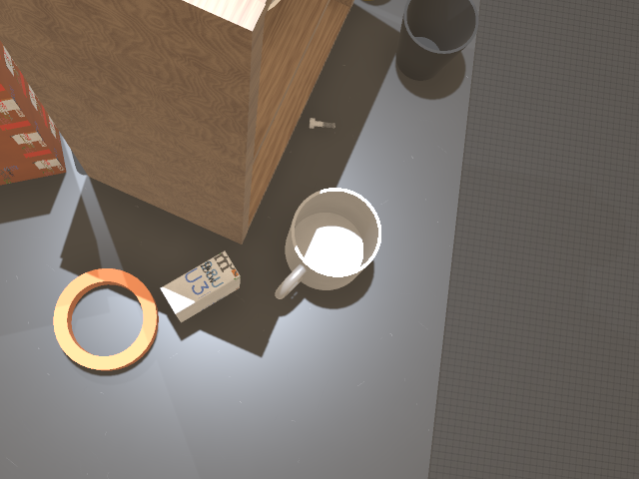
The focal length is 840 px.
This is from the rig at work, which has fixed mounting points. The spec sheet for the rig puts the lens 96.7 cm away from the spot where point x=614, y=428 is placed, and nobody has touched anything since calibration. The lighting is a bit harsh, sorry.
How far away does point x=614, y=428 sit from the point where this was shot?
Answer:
96.7 cm
